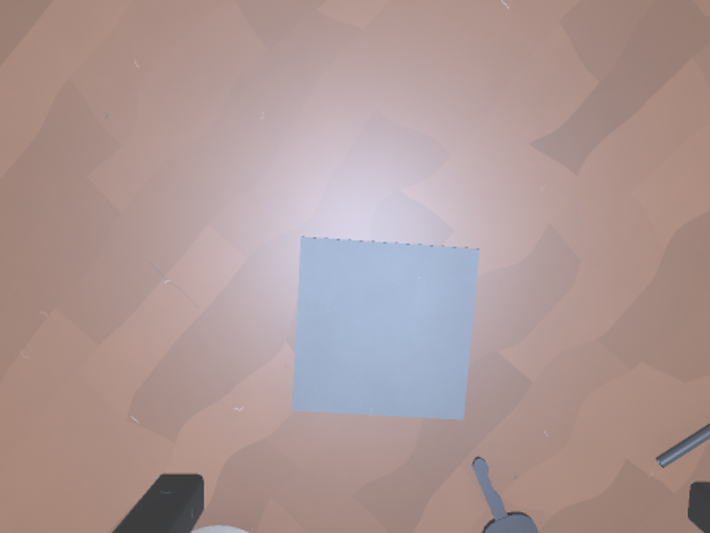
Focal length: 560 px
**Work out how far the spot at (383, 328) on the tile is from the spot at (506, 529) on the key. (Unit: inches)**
4.7 inches

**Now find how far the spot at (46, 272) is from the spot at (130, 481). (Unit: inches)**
4.2 inches

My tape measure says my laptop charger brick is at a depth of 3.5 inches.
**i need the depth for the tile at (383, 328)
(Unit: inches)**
10.2 inches

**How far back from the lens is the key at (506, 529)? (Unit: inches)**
10.5 inches

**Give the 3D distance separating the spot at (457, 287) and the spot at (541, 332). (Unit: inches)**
1.8 inches

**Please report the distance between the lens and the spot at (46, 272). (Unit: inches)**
10.1 inches

